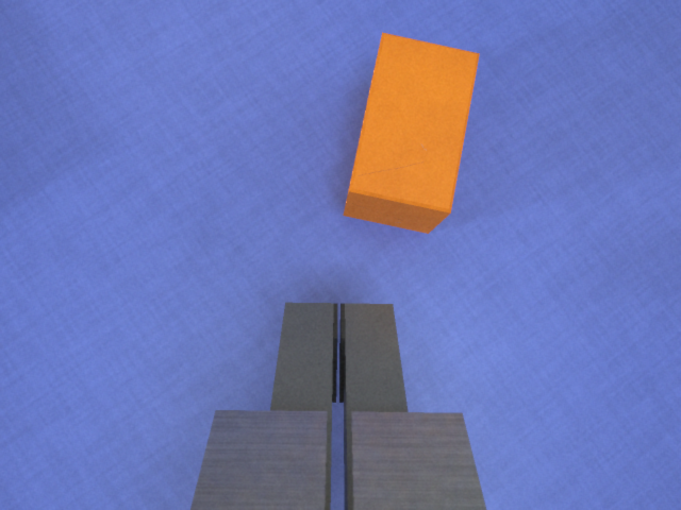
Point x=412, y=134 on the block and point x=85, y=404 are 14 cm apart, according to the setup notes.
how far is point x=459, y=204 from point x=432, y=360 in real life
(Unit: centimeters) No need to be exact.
6 cm.
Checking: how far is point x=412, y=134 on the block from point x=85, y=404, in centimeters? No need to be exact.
14 cm.
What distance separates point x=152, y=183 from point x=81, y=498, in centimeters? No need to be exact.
11 cm.
